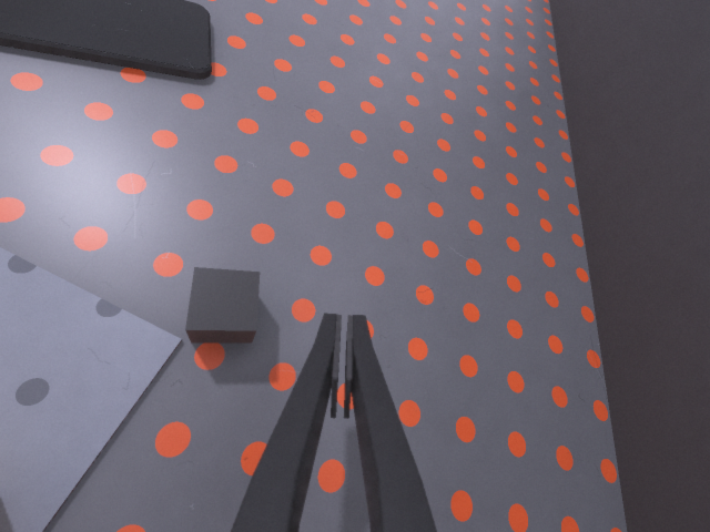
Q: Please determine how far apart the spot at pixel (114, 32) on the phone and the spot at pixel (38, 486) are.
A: Approximately 258 millimeters.
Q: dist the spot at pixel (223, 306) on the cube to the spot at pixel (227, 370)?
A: Approximately 39 millimeters.
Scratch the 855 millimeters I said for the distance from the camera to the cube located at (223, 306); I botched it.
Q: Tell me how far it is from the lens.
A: Approximately 150 millimeters.
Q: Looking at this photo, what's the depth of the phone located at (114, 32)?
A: Approximately 215 millimeters.
